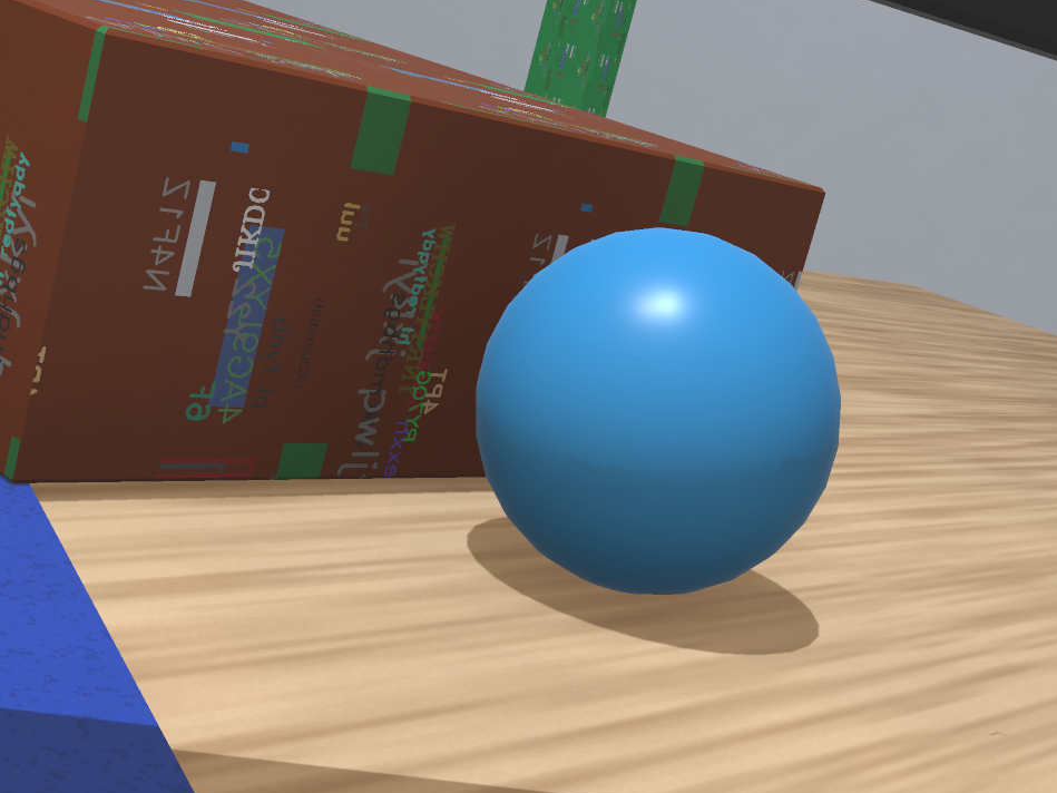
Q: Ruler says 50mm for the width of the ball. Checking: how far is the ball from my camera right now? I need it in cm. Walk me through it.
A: True size = 5.0 cm (as stated)
Opposite edges: (476, 410), (840, 410)
Size in the image = 840 − 476 = 364 px
Focal length ≈ 1730 px
Depth = focal length × true size / size in the image = 1730 × 5.0 / 364 = 23.8 cm
